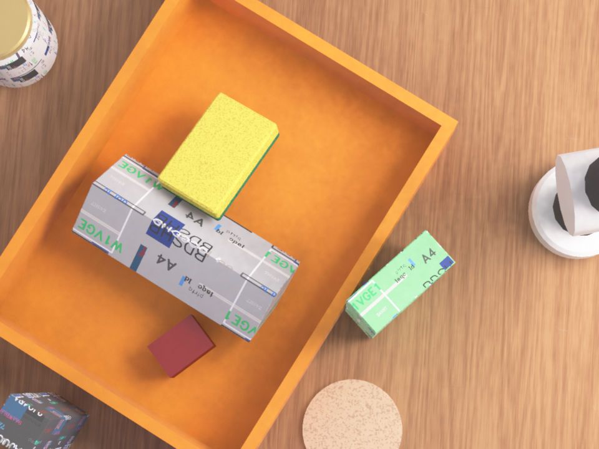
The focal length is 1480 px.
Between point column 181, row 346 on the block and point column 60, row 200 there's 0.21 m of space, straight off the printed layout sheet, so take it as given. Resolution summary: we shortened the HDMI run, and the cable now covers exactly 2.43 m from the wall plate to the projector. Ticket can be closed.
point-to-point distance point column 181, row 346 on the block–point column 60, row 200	0.21 m
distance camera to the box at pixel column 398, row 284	1.44 m
